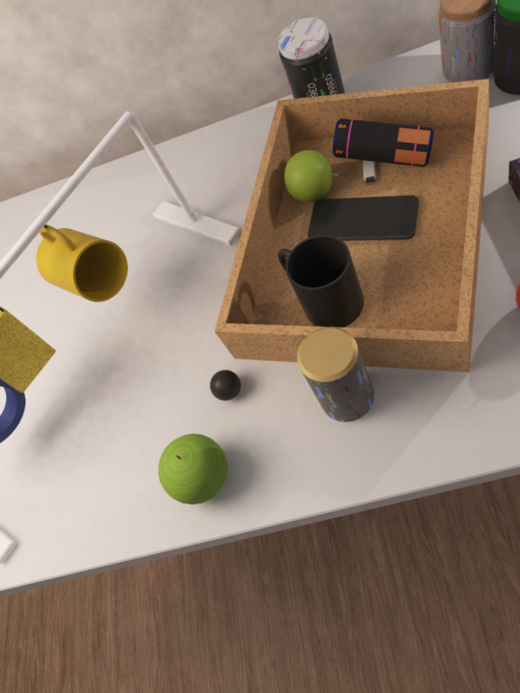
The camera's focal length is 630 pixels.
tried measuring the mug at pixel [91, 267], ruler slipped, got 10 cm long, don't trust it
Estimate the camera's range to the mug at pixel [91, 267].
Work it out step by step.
Physical span ≈ 11.8 cm
Opposite edges: (37, 251), (125, 278)
Apparent span = √((125 - 37)² + (278 - 251)²) = 92 px
Distance from the camera = focal length × physical span / apparent span = 630 × 11.8 / 92 = 80.8 cm
